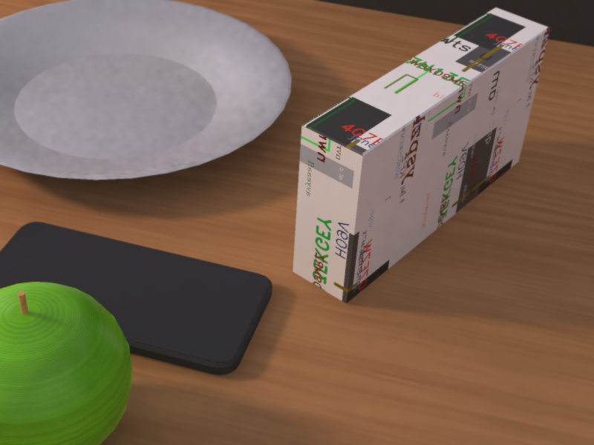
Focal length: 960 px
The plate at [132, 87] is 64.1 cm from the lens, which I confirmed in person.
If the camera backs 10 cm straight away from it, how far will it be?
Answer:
74.1 cm
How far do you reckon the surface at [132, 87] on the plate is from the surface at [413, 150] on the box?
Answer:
Approximately 24.4 cm
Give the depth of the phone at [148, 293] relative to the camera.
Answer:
Approximately 48 cm
